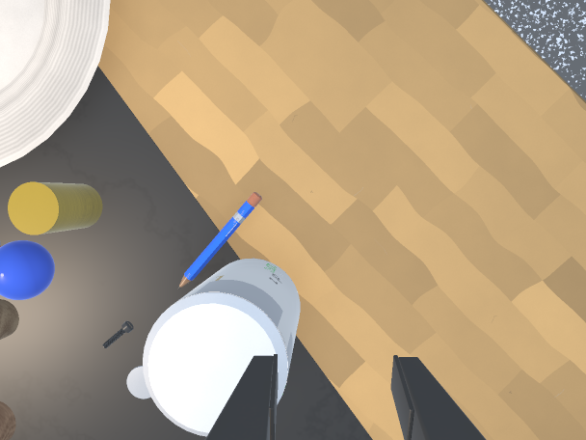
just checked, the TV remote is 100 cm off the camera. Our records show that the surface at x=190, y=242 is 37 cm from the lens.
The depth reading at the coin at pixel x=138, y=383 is 37.6 cm.
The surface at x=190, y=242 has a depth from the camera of 37 cm.
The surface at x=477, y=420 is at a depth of 36.6 cm.
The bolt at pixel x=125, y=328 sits 36.8 cm from the camera.
